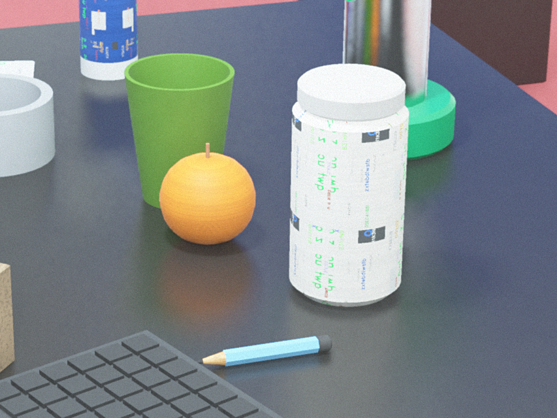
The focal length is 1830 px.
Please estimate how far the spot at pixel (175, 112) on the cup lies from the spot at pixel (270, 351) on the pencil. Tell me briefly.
Somewhere around 23.3 cm.
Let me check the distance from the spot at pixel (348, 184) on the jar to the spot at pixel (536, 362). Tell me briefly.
That's roughly 15.8 cm.
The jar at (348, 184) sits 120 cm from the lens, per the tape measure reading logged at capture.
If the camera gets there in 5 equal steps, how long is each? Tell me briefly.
That would be 24 cm.
